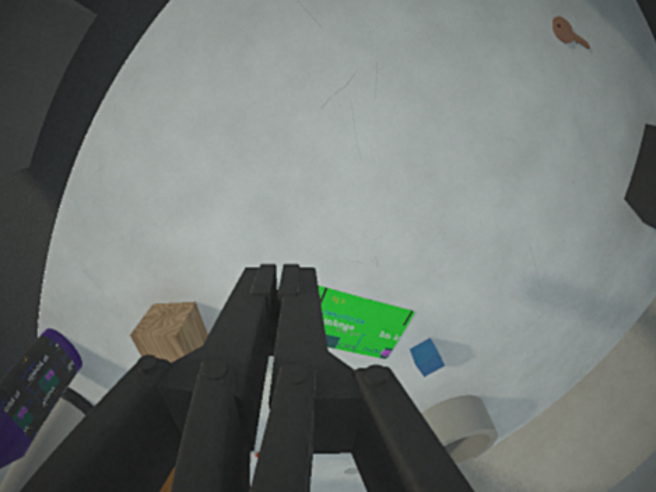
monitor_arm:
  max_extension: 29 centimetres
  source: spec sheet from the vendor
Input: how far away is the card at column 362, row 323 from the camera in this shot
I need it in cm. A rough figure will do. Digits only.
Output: 22
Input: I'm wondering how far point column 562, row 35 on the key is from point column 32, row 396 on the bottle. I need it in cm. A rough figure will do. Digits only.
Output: 55
